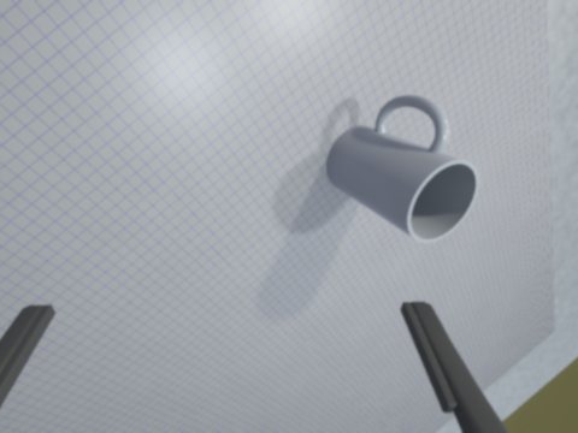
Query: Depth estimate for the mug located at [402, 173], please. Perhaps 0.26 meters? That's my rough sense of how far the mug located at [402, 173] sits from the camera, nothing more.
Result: 0.27 meters
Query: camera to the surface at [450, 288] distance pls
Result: 0.569 meters
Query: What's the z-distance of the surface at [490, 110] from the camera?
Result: 0.423 meters
